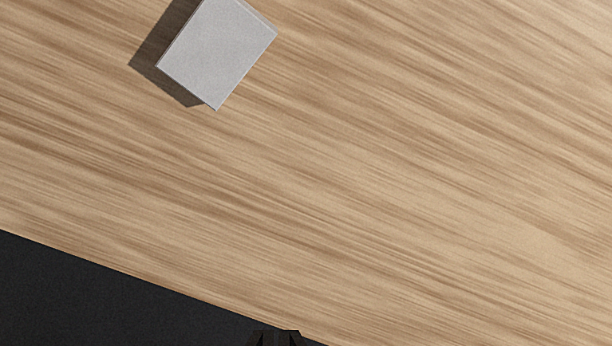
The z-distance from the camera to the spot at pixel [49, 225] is 41.2 centimeters.
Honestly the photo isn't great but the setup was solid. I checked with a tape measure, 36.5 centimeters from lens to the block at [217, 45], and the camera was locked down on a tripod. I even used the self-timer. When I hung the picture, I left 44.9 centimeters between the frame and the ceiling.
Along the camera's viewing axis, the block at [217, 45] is 36.5 centimeters out.
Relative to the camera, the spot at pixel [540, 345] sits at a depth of 53.1 centimeters.
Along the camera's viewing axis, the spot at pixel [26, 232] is 45.1 centimeters out.
